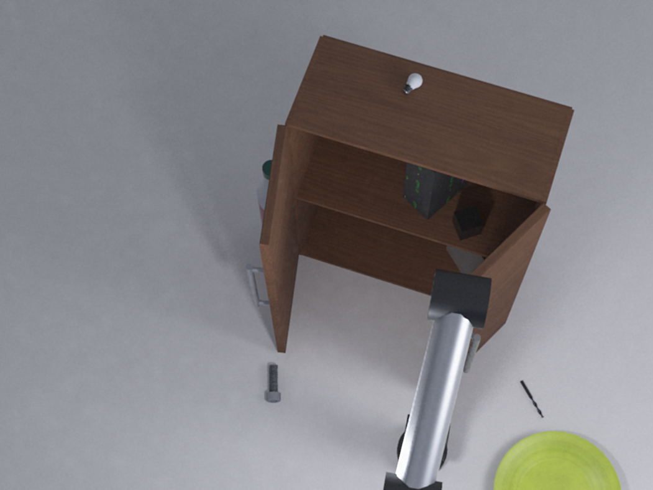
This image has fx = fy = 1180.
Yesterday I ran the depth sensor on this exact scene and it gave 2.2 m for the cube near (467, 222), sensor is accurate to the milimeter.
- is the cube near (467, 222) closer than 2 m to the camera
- No
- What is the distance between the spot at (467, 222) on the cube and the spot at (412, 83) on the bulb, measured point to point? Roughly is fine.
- 0.3 m
